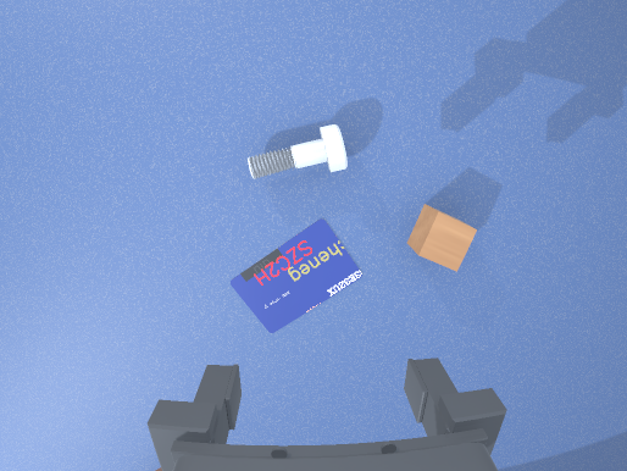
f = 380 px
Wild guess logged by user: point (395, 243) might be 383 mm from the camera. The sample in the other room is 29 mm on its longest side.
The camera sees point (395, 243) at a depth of 277 mm.
